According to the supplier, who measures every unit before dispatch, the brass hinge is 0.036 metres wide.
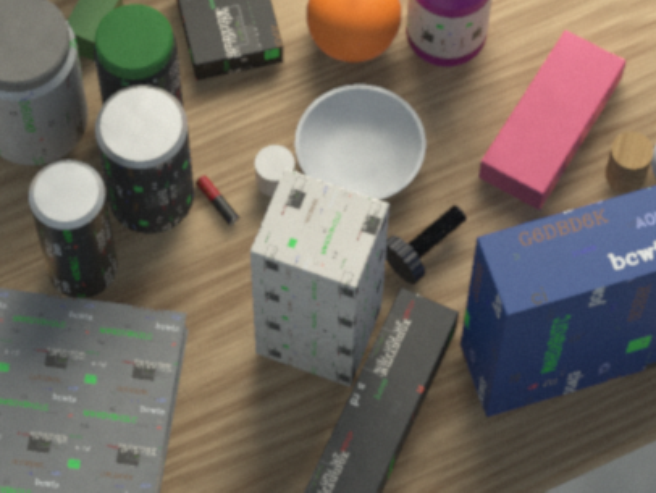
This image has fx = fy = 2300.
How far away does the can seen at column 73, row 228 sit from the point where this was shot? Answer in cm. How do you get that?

True size ≈ 5.0 cm
Edges: (39, 236), (109, 222)
Size in pixels = sqrt((109 - 39)^2 + (236 - 222)^2) = 71 px
Depth = focal length * true size / size in pixels = 2300 * 5.0 / 71 = 162.0 cm
